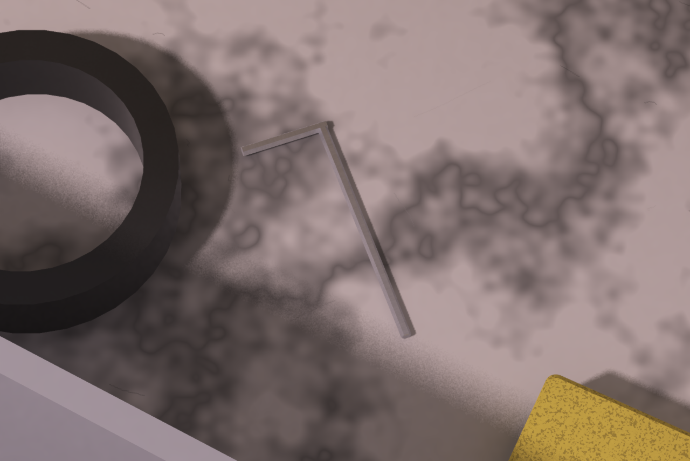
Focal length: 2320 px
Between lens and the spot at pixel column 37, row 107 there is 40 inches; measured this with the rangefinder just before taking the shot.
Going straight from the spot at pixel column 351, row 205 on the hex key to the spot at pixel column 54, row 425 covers 8.7 inches.
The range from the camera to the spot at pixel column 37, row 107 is 40 inches.
